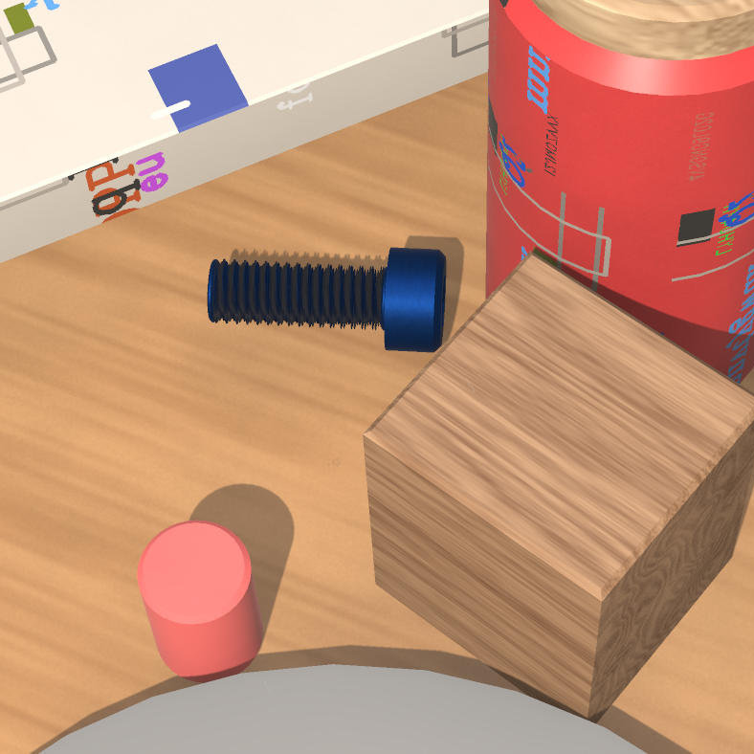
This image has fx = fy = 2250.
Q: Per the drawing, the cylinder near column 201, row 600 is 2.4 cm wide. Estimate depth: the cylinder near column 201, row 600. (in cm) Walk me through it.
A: True span = 2.4 cm (your figure)
Edge pixels: (147, 614), (254, 586)
Span in pixels = sqrt((254 - 147)**2 + (614 - 586)**2) = 111 px
Depth = focal length * true span / span in pixels = 2250 * 2.4 / 111 = 48.6 cm
